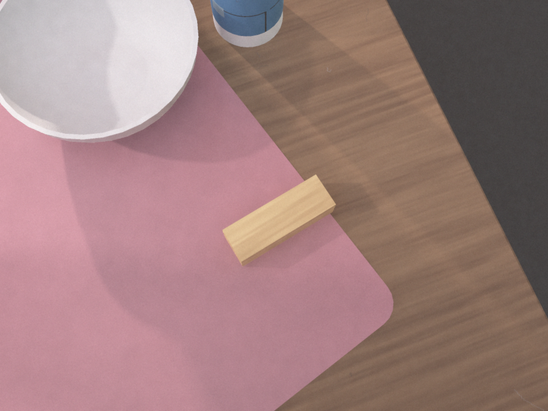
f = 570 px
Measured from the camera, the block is 35 cm away.
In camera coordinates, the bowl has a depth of 41 cm.
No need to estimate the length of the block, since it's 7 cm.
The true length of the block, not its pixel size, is 7 cm.
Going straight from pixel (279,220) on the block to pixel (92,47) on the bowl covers 19 cm.
